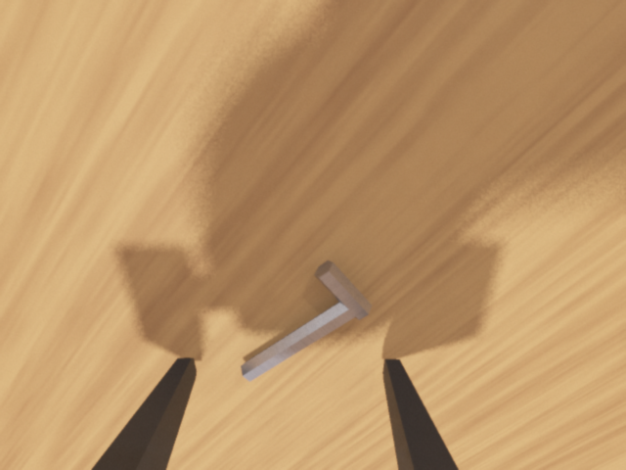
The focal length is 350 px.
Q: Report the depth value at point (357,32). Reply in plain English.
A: That's 7.7 cm.
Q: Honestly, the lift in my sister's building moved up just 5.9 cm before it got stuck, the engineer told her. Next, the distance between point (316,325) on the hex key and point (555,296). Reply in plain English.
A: They're about 7.6 cm apart.
